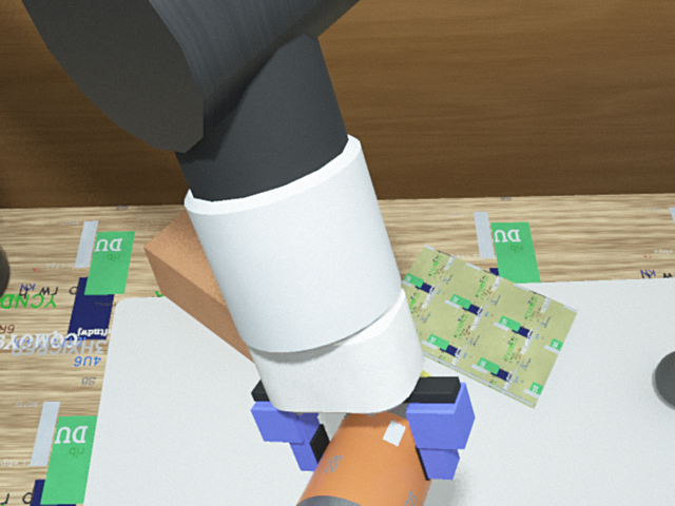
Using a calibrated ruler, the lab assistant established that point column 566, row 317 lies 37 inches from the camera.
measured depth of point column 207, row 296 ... 34 inches
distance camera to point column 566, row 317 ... 37 inches
